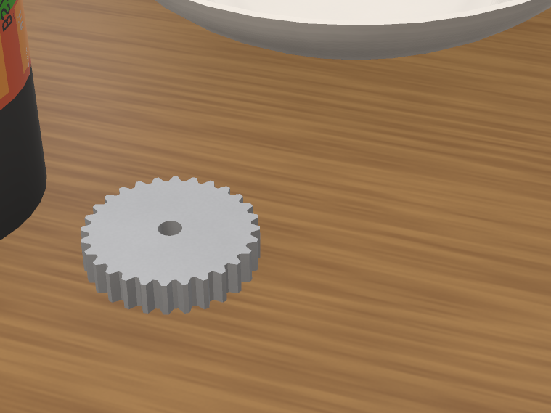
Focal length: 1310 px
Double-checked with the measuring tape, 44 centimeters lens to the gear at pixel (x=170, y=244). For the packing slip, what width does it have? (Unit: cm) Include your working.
Depth = 44.0 cm (as stated)
Edge pixels: (82, 252), (259, 238)
Span in pixels = sqrt((259 - 82)**2 + (252 - 238)**2) = 178 px
Real span = depth * span in pixels / focal length = 44.0 * 178 / 1310 = 6.0 cm
